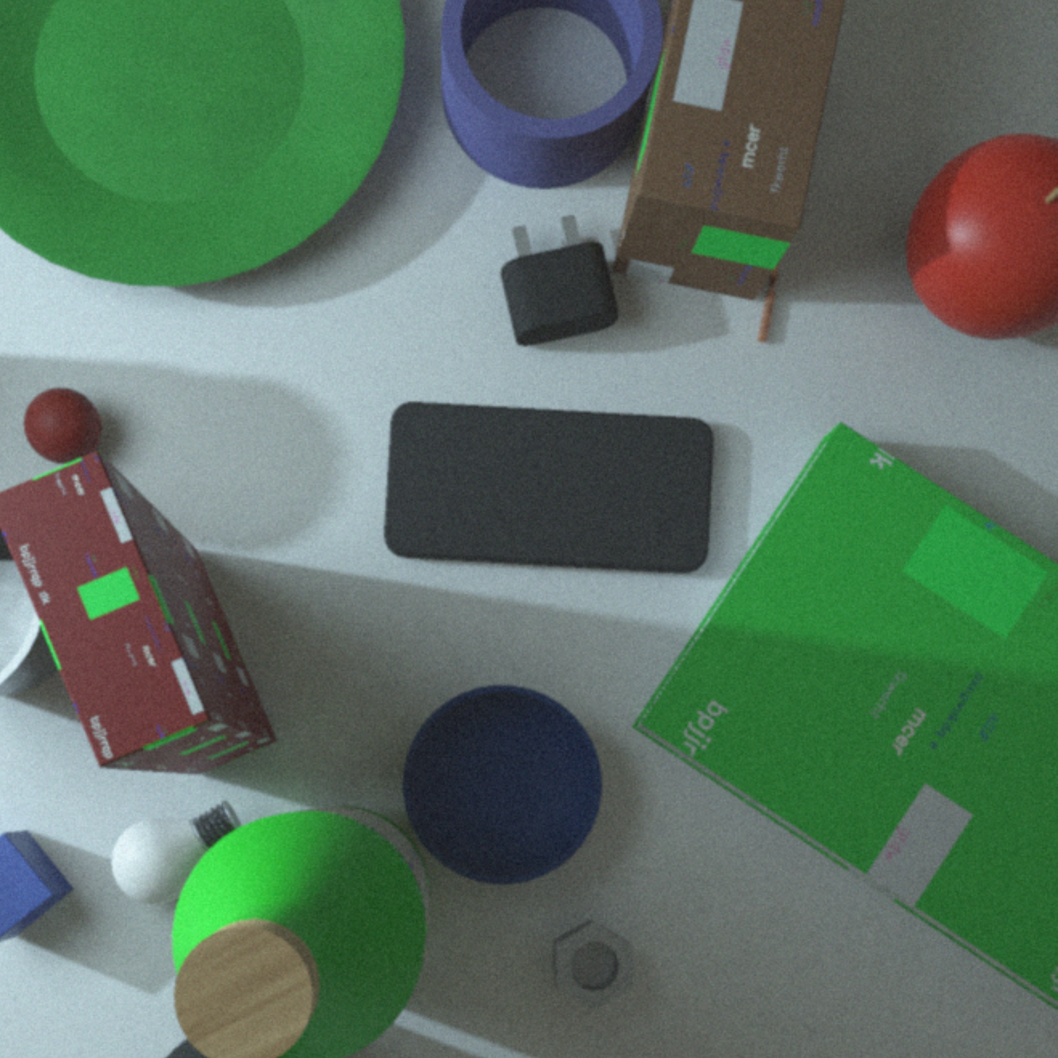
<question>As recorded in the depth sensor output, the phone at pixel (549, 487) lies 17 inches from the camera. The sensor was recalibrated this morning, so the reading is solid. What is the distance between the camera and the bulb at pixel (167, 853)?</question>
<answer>16 inches</answer>
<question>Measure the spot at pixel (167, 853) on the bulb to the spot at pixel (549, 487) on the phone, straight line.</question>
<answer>6.5 inches</answer>
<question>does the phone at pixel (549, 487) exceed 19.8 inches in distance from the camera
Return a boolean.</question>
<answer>false</answer>
